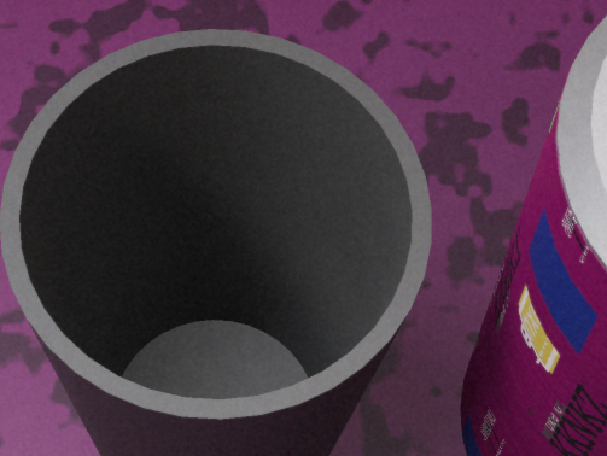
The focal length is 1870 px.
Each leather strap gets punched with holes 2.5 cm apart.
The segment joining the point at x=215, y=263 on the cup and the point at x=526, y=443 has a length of 7.1 cm.
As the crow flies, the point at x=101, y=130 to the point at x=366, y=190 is 4.4 cm.
